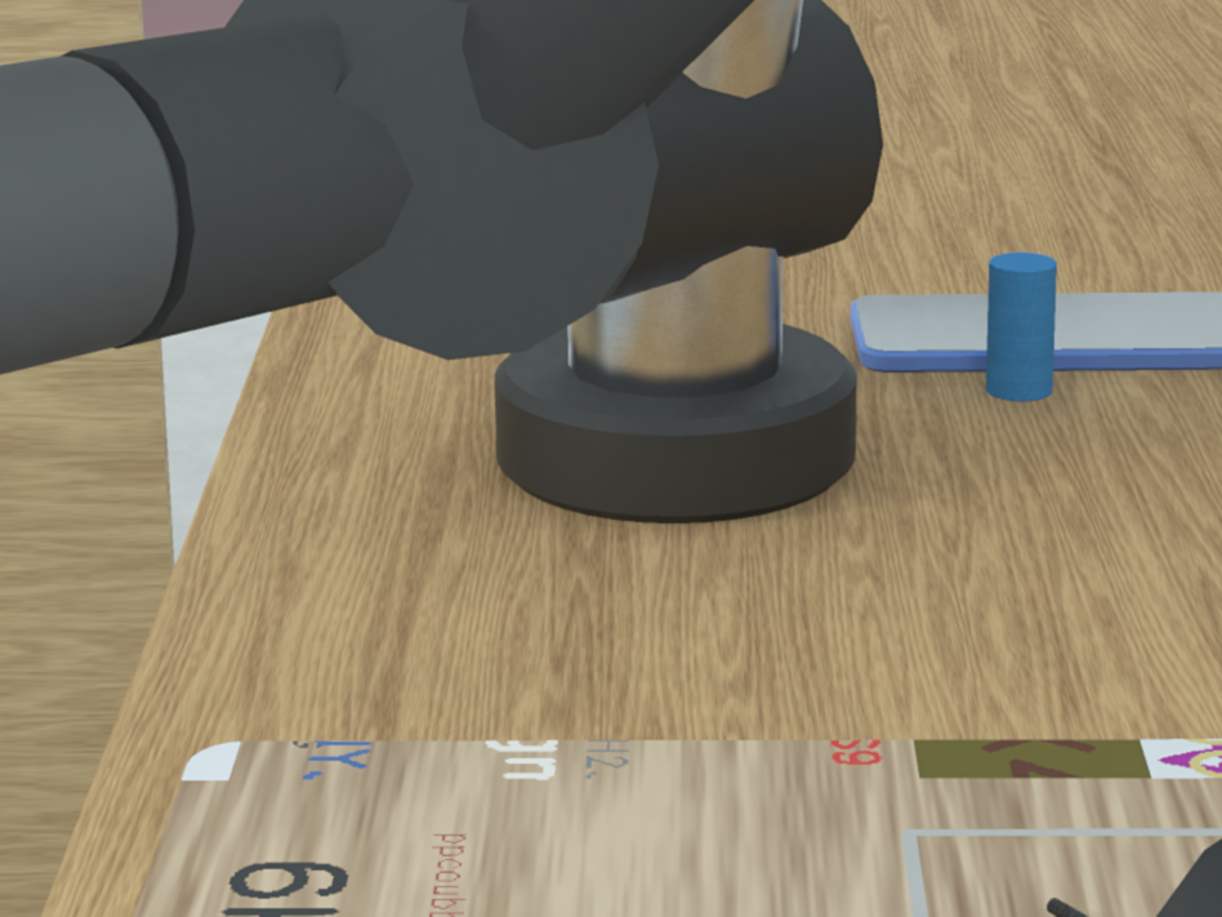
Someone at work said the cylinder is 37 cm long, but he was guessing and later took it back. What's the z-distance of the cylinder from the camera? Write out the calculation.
Actual span ≈ 5.2 cm
Edges: (1018, 400), (1023, 253)
Span in pixels = √((1023 - 1018)² + (400 - 253)²) = 147 px
Focal length ≈ 3150 px
Distance = focal length · actual span / span in pixels = 3150 · 5.2 / 147 = 111.4 cm
